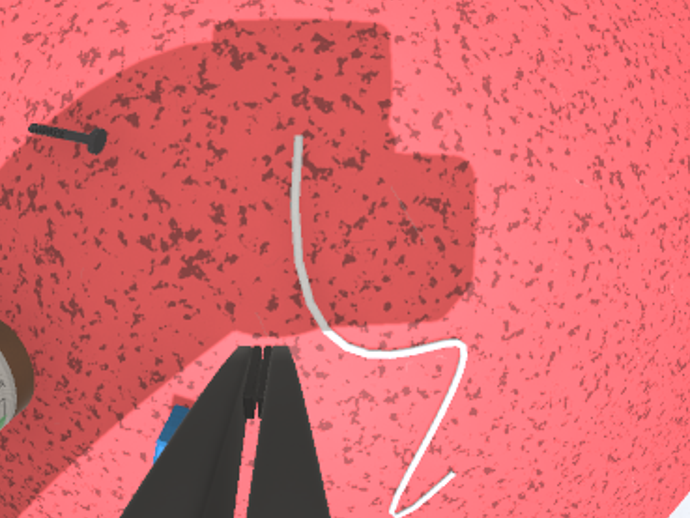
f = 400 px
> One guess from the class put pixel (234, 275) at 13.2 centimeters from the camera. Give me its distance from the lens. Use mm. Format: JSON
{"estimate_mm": 135}
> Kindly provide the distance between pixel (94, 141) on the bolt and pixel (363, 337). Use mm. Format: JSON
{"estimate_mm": 118}
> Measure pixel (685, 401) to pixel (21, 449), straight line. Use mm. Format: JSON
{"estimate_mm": 378}
